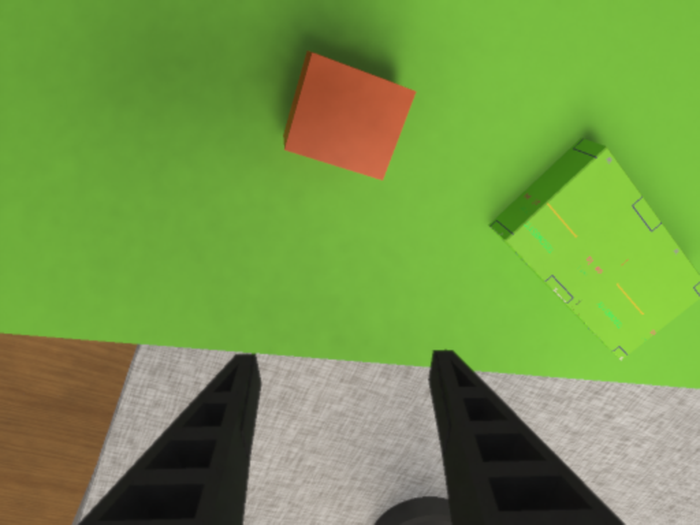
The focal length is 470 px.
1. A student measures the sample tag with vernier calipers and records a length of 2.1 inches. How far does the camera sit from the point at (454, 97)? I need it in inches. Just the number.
10.4
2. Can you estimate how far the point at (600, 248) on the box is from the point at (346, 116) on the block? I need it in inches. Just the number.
7.2
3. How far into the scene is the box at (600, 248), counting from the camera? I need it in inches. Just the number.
11.5
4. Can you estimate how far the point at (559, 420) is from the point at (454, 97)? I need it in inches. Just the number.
11.4
